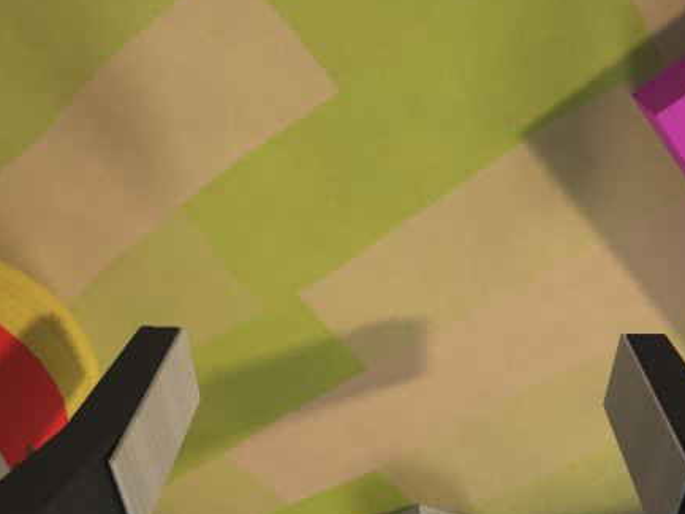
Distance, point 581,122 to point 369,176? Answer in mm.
44 millimetres

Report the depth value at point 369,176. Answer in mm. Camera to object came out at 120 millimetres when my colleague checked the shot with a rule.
120 millimetres

